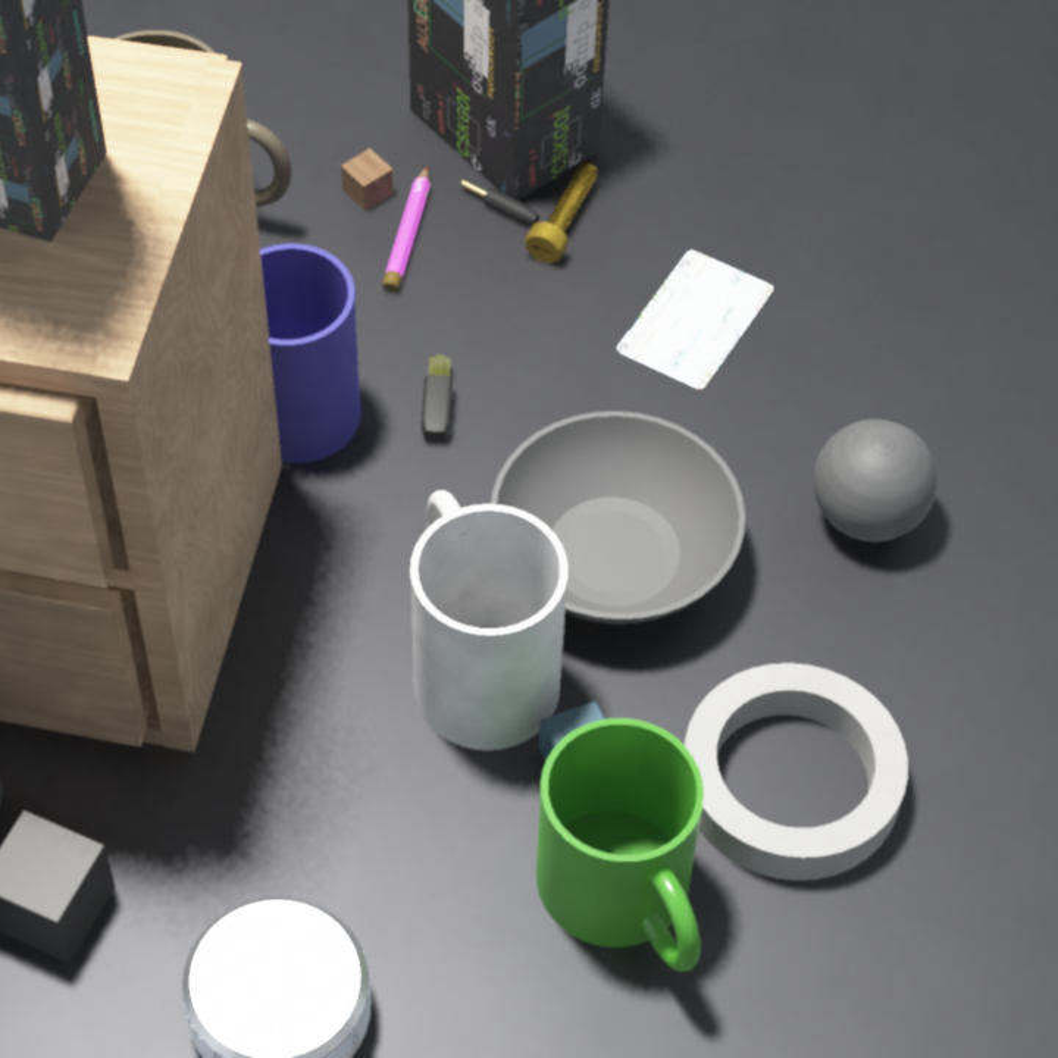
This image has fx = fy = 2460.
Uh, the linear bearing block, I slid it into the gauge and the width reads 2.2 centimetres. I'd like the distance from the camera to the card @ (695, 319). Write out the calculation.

Actual span ≈ 5.3 cm
Endpoints: (657, 292), (732, 345)
Span in the image = √((732 - 657)² + (345 - 292)²) = 92 px
Distance = focal length × actual span / span in the image = 2460 × 5.3 / 92 = 141.7 cm
